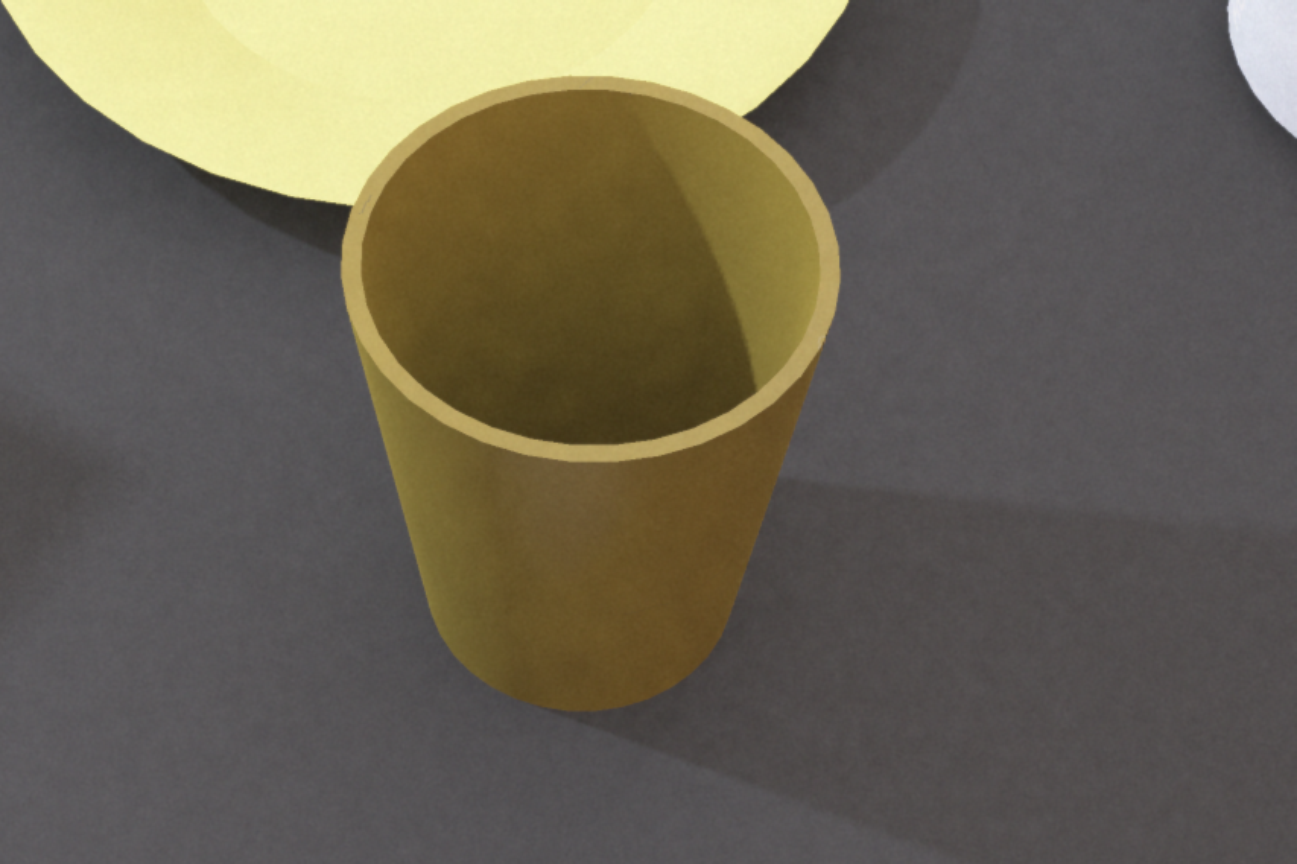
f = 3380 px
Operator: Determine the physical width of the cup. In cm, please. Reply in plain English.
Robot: Approximately 7.2 centimeters.
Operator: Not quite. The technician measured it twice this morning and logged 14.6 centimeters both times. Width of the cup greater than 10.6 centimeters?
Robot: yes
